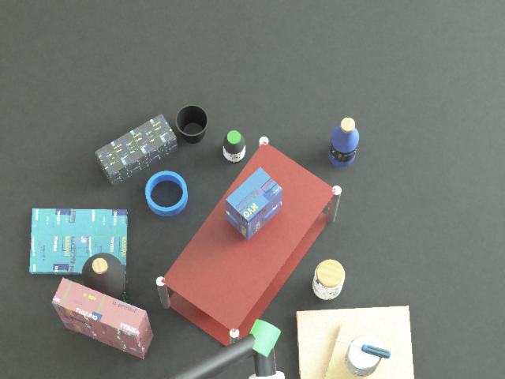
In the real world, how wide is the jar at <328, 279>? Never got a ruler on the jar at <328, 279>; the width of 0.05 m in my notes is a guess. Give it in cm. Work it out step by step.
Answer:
Depth ≈ 352.3 cm
Edges: (314, 275), (342, 283)
Size in pixels = √((342 − 314)² + (283 − 275)²) = 29 px
Focal length ≈ 1640 px
Physical size = depth × size in pixels ÷ focal length = 352.3 × 29 ÷ 1640 = 6.2 cm
